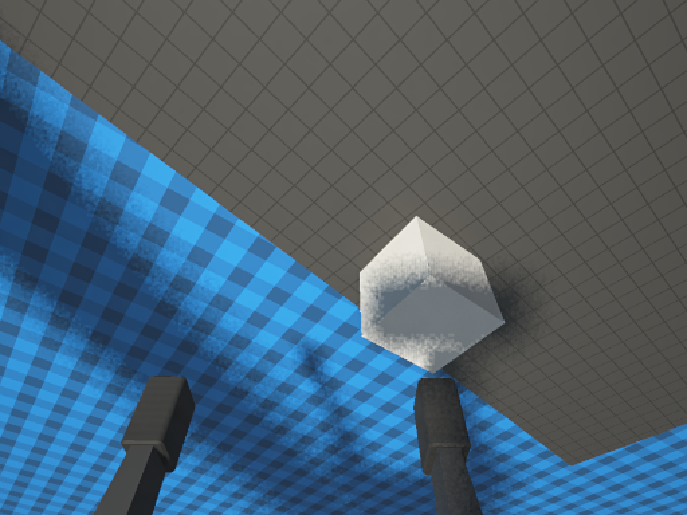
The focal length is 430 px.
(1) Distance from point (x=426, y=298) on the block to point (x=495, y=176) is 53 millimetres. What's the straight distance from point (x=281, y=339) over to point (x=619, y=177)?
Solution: 160 millimetres
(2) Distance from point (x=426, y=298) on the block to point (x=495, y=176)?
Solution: 53 millimetres
